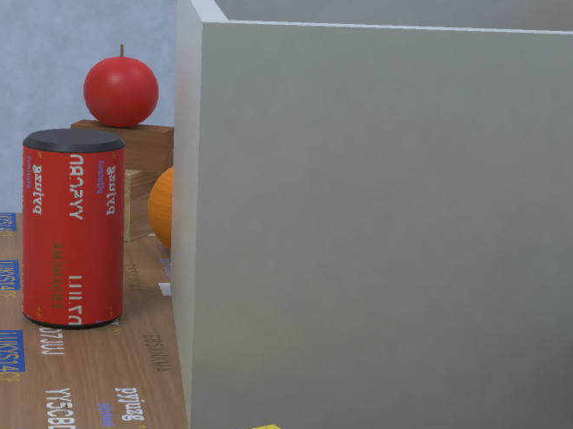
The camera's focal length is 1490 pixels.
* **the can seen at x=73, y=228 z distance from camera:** 94.3 cm
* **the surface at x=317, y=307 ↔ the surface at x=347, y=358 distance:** 3.3 cm
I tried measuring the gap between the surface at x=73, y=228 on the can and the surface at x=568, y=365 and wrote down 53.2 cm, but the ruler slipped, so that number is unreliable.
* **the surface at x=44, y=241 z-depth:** 94.8 cm
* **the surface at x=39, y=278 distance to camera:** 95.6 cm
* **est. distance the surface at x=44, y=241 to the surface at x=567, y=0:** 40.1 cm
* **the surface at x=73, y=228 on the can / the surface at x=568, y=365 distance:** 32.8 cm
